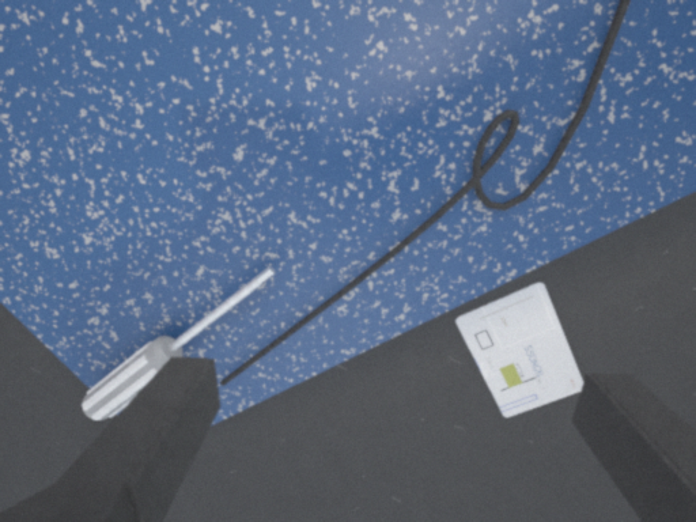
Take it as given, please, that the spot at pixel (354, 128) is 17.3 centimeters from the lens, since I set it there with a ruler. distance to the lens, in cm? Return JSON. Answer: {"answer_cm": 17.3}
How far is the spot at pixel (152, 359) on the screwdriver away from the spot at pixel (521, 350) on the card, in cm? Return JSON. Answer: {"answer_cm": 21}
